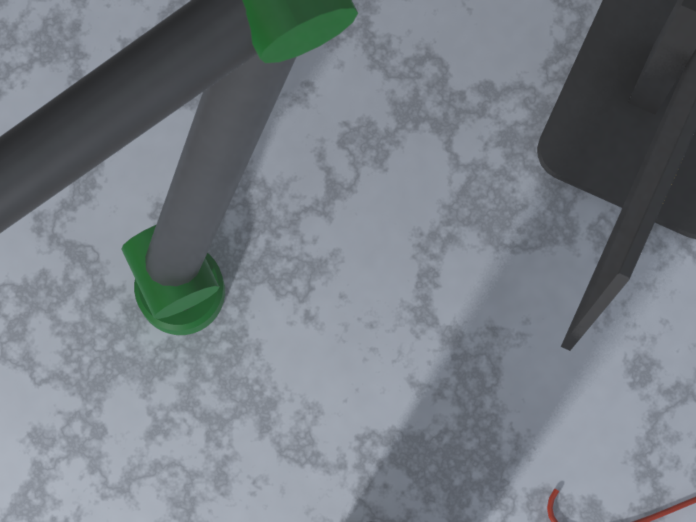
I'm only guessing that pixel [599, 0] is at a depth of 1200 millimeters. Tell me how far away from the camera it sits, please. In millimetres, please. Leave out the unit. 1732
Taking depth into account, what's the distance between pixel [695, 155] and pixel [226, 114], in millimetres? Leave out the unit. 634
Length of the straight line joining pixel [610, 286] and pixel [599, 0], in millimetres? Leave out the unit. 518
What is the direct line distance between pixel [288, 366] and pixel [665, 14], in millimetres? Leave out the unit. 434
